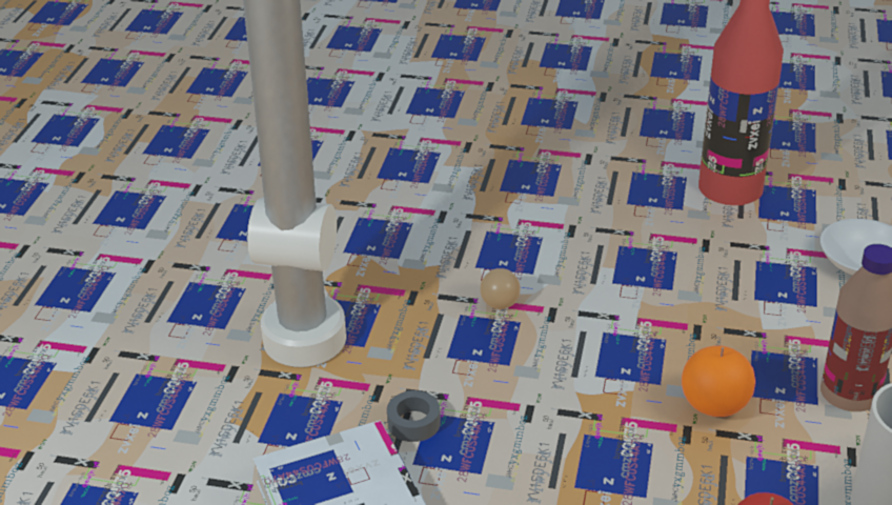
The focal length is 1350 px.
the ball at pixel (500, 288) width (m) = 0.04
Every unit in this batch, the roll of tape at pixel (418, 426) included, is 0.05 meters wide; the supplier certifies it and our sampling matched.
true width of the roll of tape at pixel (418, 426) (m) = 0.05
